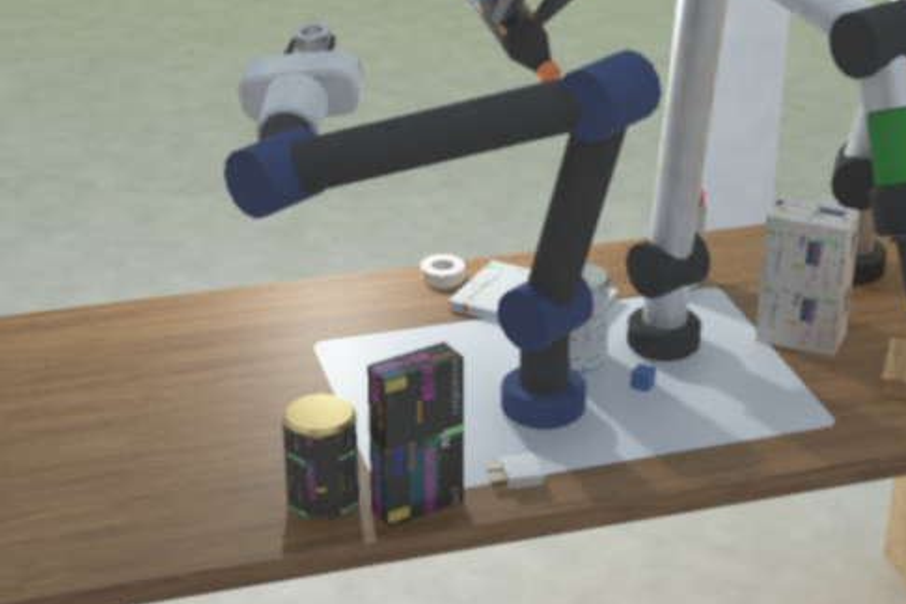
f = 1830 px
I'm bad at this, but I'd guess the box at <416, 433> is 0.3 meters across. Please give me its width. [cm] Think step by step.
Depth ≈ 182.6 cm
Edge pixels: (370, 434), (463, 434)
Apparent span = 463 − 370 = 93 px
Physical span = depth × apparent span ÷ focal length = 182.6 × 93 ÷ 1830 = 9.3 cm
